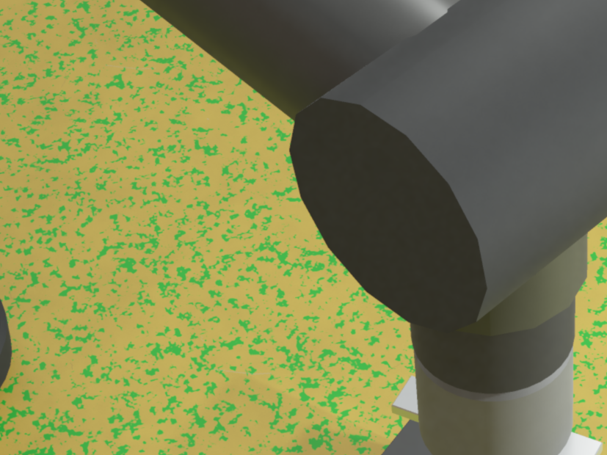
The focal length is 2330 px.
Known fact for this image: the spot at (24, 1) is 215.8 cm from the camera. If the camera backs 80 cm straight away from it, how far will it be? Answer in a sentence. That comes to 295.8 cm.
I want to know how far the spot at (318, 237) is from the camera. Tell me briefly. 194.2 cm from the camera.
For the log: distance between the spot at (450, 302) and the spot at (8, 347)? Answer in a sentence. I get 86.6 cm.
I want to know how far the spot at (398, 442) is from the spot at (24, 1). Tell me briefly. 67.6 cm
